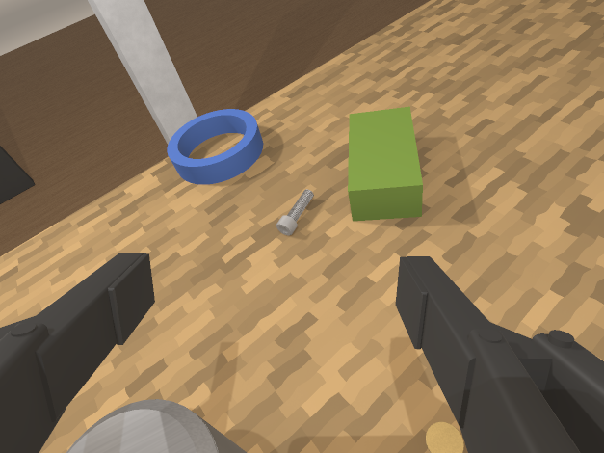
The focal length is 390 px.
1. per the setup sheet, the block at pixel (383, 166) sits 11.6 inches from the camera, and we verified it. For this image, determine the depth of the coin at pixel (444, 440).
7.7 inches
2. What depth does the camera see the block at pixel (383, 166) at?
11.6 inches
